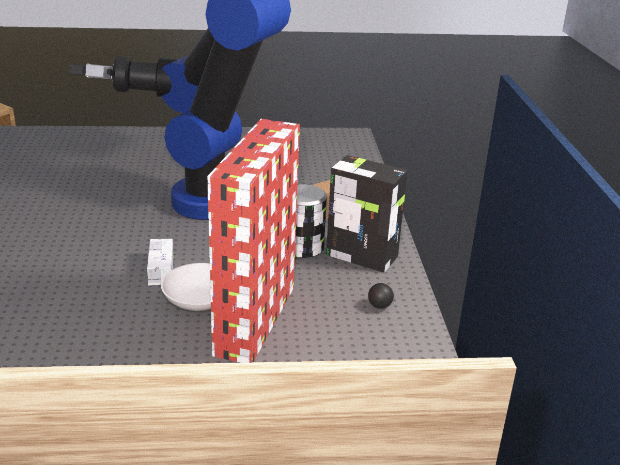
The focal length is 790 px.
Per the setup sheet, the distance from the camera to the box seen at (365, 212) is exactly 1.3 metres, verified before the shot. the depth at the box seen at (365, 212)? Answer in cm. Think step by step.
Depth ≈ 130.0 cm (given)
Answer: 130.0 cm
